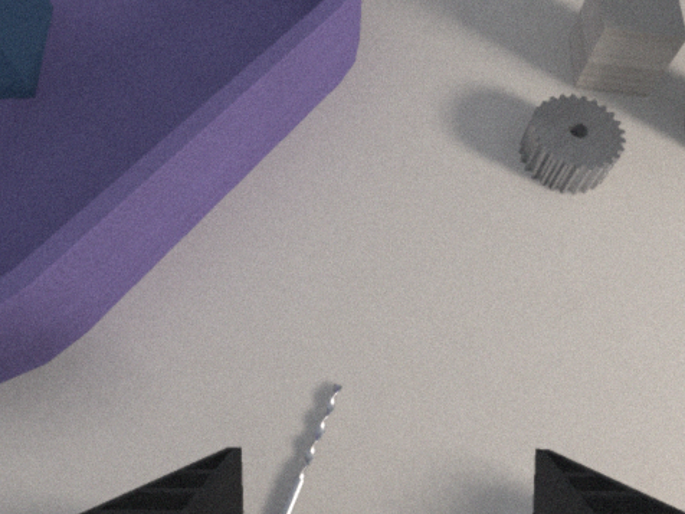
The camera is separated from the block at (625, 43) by 0.25m.
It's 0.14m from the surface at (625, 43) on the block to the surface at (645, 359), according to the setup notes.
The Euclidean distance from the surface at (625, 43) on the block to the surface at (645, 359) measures 0.14m.
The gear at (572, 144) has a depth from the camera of 0.24m.
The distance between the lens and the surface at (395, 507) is 0.19m.
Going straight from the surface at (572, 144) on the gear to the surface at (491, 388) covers 0.11m.
